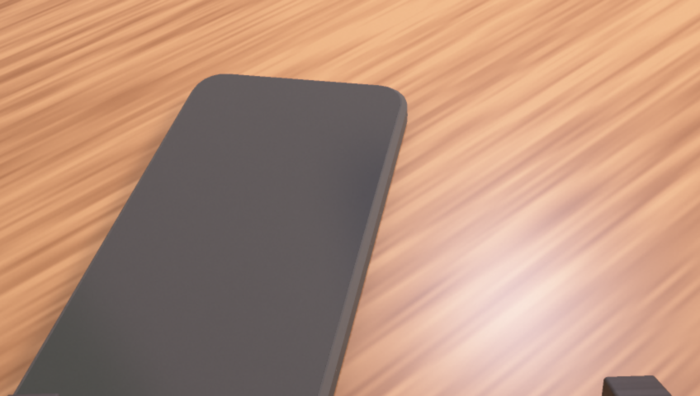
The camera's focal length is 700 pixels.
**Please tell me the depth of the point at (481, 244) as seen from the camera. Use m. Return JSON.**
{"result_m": 0.187}

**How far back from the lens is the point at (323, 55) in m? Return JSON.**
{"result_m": 0.25}

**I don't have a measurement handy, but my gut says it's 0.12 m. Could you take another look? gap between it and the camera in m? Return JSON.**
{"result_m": 0.25}

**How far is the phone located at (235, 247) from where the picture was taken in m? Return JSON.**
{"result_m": 0.184}

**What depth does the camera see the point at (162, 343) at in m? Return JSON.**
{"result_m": 0.166}

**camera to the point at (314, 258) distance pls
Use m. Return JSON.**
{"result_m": 0.179}

